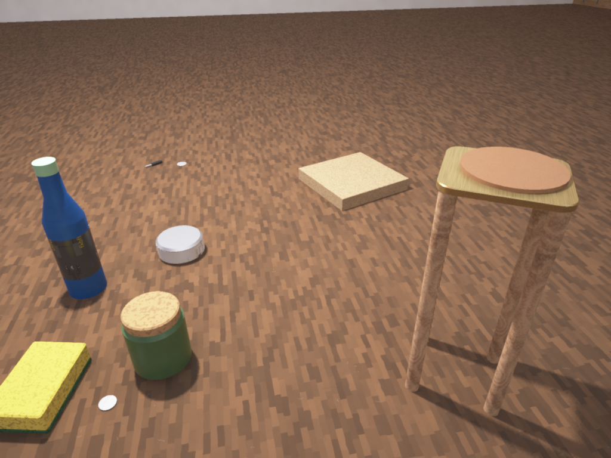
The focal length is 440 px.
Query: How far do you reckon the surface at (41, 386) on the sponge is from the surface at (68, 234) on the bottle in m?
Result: Roughly 0.223m.
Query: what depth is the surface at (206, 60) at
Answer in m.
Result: Roughly 2.253m.
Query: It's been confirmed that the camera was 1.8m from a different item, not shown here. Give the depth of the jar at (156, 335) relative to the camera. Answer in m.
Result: Roughly 0.544m.
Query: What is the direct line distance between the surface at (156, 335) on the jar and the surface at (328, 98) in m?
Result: Roughly 1.312m.
